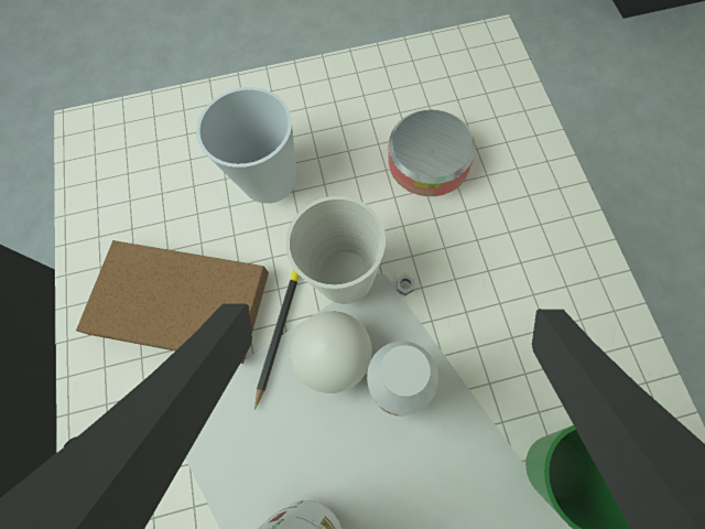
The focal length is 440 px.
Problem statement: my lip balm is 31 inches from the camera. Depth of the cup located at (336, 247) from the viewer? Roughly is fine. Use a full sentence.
The depth of the cup located at (336, 247) is 16 inches.
